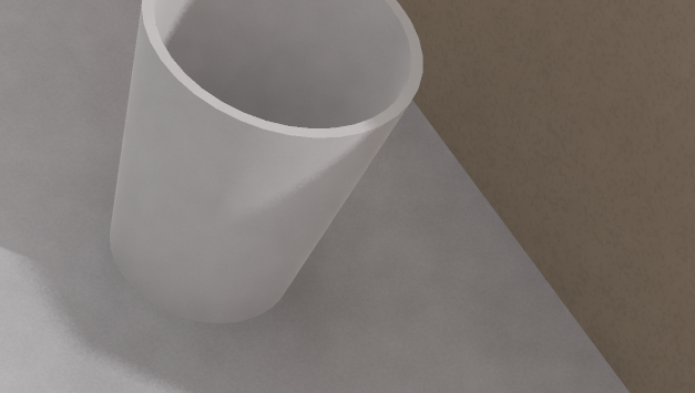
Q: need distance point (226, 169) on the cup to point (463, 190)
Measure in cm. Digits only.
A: 12.9
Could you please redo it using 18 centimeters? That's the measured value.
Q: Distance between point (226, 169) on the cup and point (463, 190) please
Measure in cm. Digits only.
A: 18
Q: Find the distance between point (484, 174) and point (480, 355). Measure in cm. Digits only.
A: 8.9
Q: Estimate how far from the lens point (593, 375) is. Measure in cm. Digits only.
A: 96.5
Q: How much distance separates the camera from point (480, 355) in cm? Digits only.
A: 95.5
